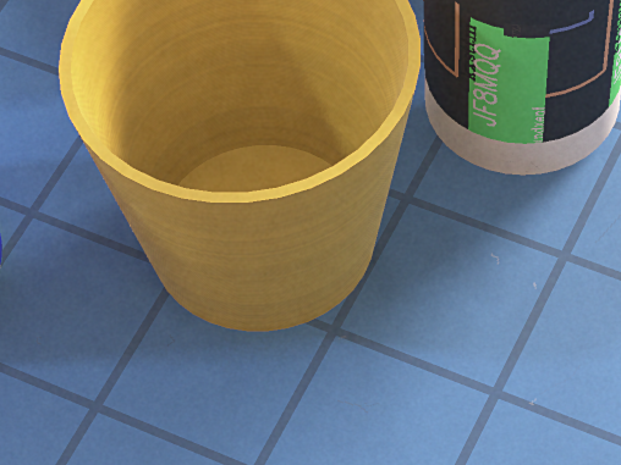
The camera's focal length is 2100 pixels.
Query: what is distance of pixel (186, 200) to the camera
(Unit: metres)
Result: Approximately 0.498 meters.
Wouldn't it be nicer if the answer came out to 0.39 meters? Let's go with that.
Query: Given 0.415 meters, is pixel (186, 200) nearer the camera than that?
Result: No.
